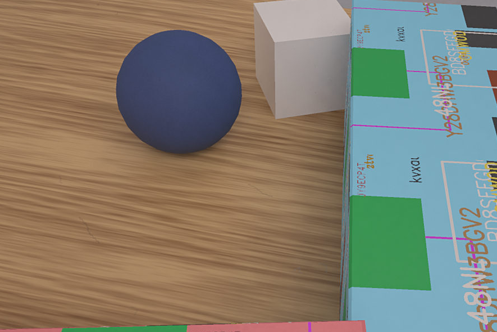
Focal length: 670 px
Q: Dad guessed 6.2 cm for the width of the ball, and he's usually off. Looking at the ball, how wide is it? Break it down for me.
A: Depth ≈ 30.1 cm
Edges: (115, 91), (241, 91)
Apparent size = 241 - 115 = 126 px
Real size = depth * apparent size / focal length = 30.1 * 126 / 670 = 5.7 cm
